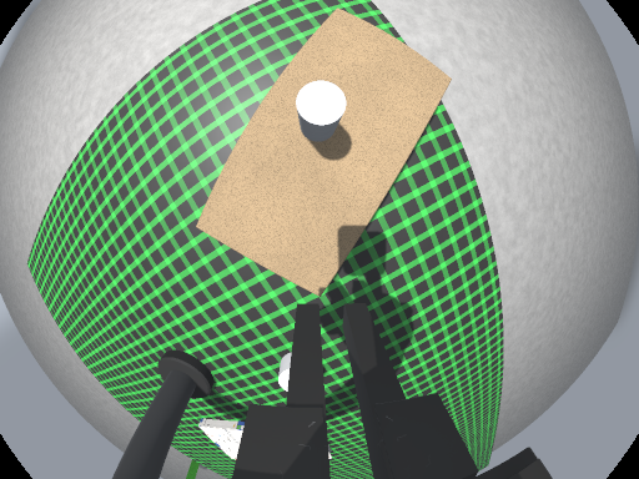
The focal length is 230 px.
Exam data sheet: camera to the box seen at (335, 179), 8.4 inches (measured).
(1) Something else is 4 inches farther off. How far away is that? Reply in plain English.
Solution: That comes to 12.4 inches.
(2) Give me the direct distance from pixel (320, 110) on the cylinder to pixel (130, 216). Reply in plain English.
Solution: 12.8 inches
